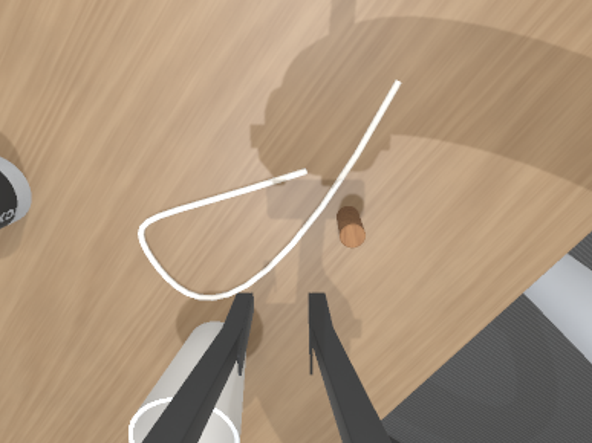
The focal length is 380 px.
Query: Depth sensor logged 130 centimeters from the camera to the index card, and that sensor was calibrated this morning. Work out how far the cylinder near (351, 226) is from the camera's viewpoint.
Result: 25.4 centimeters
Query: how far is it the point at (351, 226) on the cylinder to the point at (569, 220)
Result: 17.7 centimeters
